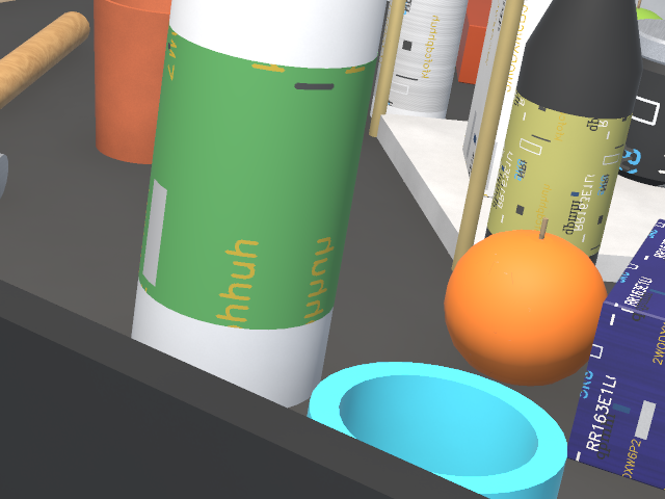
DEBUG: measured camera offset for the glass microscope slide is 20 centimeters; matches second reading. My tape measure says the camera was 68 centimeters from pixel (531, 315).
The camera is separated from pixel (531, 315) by 68 centimeters.
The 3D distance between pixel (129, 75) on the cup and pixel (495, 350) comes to 31.6 centimeters.
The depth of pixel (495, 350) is 69 centimeters.
